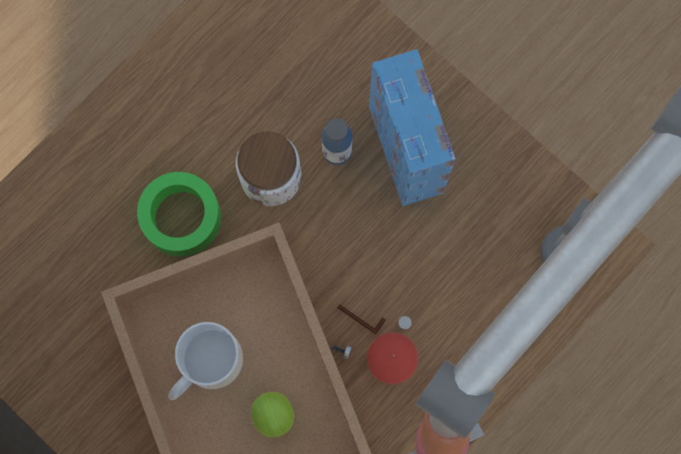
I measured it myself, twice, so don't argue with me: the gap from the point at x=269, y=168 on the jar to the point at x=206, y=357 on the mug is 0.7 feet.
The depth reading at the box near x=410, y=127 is 4 feet.
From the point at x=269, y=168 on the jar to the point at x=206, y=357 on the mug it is 0.7 feet.
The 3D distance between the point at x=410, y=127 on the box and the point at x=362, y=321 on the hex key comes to 0.8 feet.
